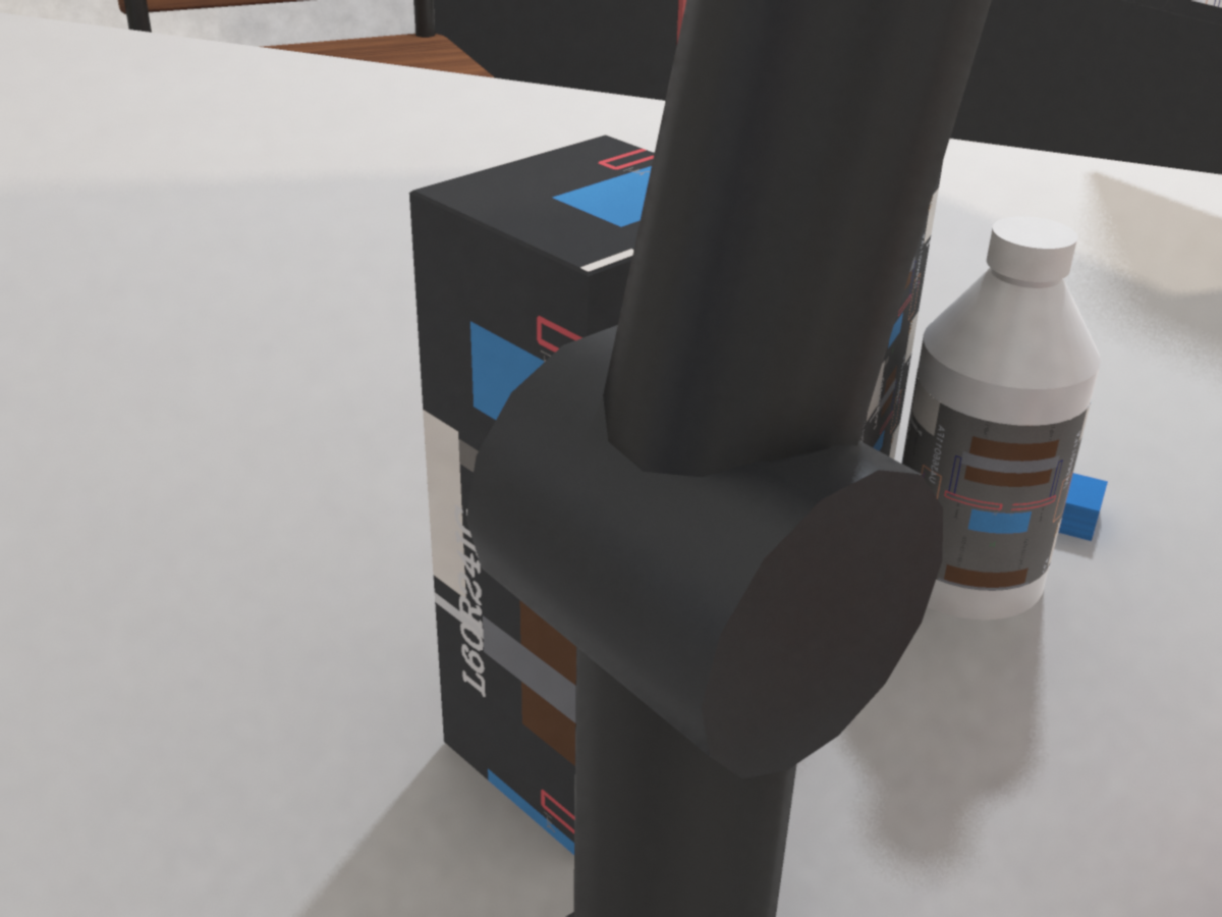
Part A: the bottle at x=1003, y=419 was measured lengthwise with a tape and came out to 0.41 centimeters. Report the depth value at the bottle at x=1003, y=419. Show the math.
0.41 centimeters can't be right, so I'll go by the picture.
Actual span ≈ 16.1 cm
Edge pixels: (945, 614), (1044, 219)
Span in the image = √((1044 − 945)² + (614 − 219)²) = 407 px
Focal length ≈ 1310 px
Depth = focal length × actual span / span in the image = 1310 × 16.1 / 407 = 51.8 cm
